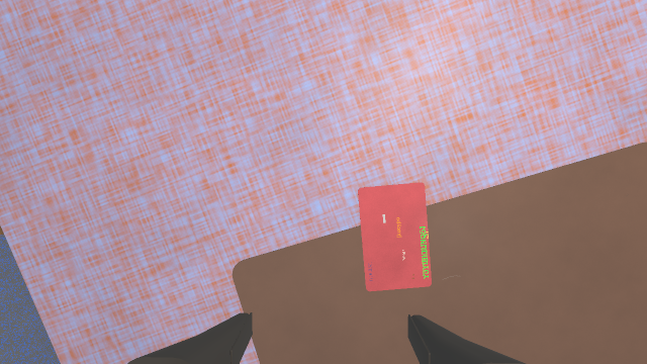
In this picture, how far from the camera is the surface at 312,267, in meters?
0.242

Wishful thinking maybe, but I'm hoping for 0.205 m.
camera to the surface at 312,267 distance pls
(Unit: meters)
0.242

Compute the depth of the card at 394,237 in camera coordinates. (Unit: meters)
0.239

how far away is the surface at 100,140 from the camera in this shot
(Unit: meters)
0.239

